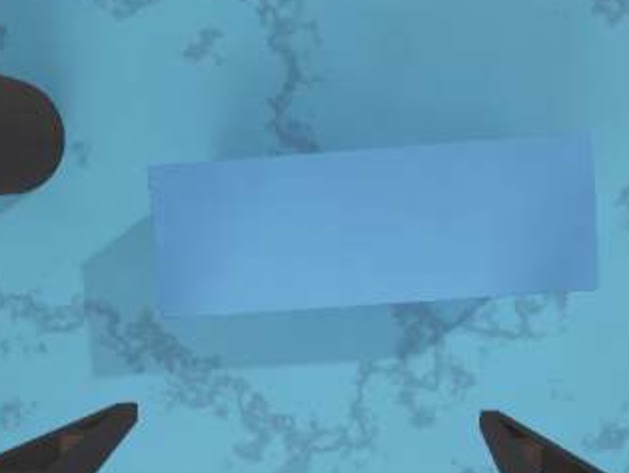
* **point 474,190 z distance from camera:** 154 mm.
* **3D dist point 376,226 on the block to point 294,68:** 87 mm.
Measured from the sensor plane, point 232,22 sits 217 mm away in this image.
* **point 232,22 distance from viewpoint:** 217 mm.
